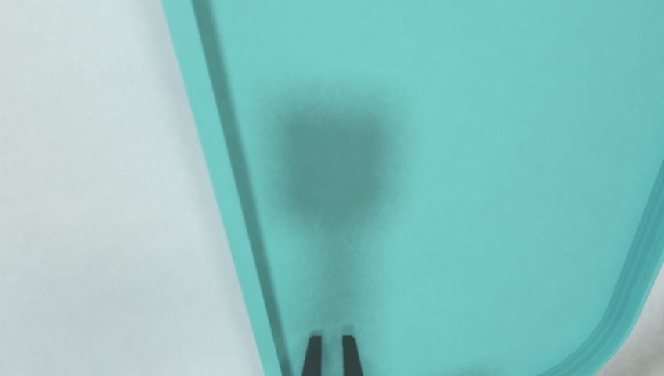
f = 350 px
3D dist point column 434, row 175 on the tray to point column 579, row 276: 106 mm.
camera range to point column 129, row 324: 93 mm.
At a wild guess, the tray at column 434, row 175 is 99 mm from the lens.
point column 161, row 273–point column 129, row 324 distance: 17 mm.
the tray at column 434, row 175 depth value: 104 mm.
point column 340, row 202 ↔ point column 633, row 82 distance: 107 mm.
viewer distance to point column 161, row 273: 90 mm.
